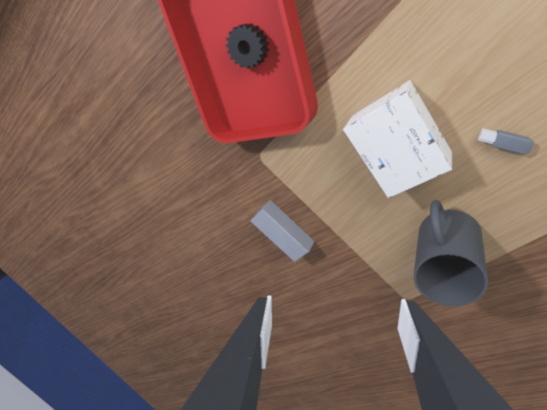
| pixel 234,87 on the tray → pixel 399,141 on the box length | 8.5 inches. |
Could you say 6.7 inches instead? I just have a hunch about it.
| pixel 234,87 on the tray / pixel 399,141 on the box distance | 8.5 inches. |
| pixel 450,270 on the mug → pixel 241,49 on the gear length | 14.4 inches. |
